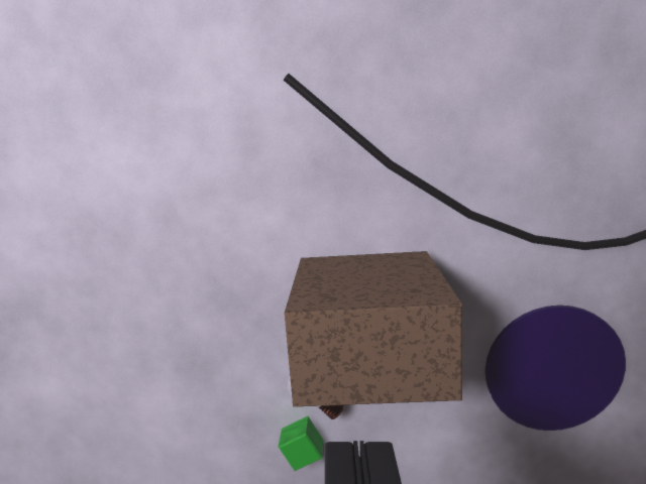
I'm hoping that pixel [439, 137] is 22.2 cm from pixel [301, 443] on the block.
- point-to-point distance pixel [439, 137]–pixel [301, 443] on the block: 22.4 cm
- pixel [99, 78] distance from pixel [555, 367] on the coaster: 35.5 cm
